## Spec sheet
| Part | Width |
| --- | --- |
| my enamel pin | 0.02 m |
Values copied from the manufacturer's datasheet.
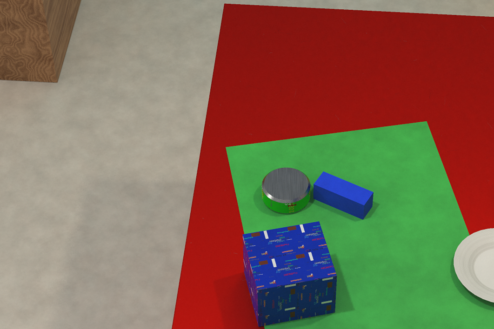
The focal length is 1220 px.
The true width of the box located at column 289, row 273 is 0.14 m.
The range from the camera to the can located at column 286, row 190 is 2.12 m.
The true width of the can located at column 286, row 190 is 0.08 m.
